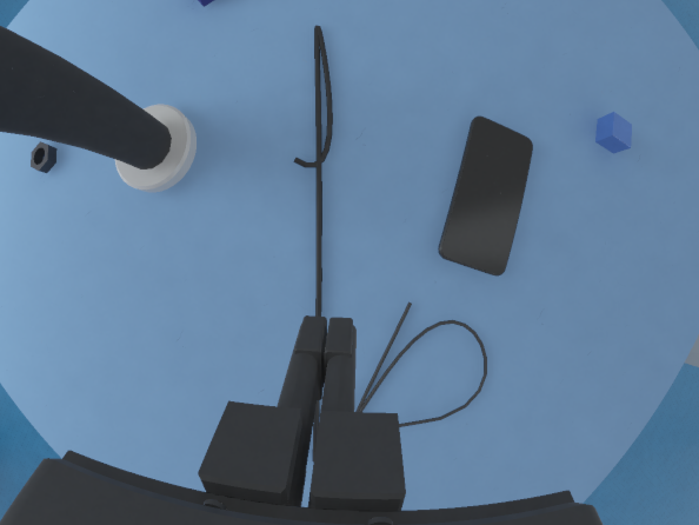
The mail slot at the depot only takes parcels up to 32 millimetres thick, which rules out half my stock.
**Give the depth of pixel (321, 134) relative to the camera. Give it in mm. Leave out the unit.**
331

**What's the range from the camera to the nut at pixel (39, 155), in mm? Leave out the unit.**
301

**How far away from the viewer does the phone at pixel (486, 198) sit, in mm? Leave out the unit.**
334

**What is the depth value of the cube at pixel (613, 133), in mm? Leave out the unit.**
316

